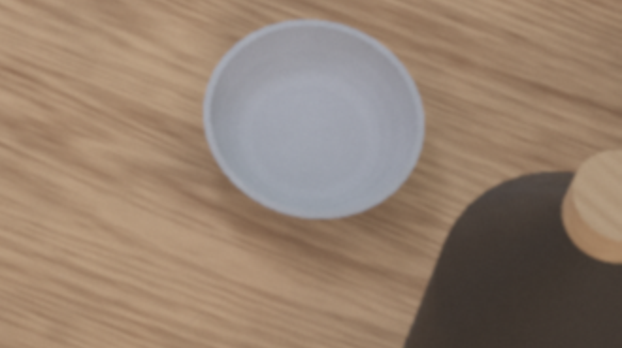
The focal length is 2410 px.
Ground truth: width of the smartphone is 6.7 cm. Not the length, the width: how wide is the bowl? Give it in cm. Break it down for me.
Depth ≈ 105.4 cm
Edge pixels: (204, 119), (423, 119)
Size in the image = 423 - 204 = 219 px
Actual size = depth · size in the image / focal length = 105.4 · 219 / 2410 = 9.6 cm
